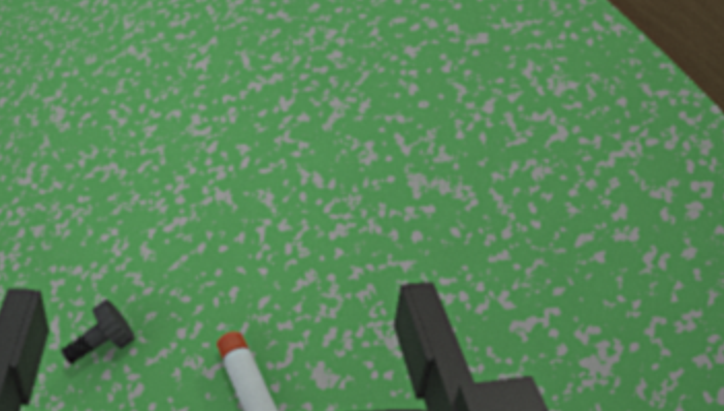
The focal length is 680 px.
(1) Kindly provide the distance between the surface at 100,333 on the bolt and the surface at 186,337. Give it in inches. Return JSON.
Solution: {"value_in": 1.6}
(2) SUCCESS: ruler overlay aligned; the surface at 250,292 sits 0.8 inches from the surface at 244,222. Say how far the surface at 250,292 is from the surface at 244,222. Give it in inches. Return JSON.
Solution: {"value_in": 0.8}
